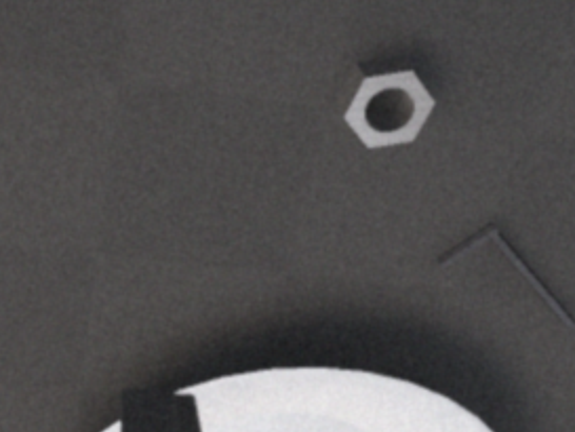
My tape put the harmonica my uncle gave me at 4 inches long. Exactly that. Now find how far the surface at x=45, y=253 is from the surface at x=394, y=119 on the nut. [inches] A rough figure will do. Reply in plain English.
My estimate is 4 inches.
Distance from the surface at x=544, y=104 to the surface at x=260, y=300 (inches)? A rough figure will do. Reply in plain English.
Approximately 4 inches.
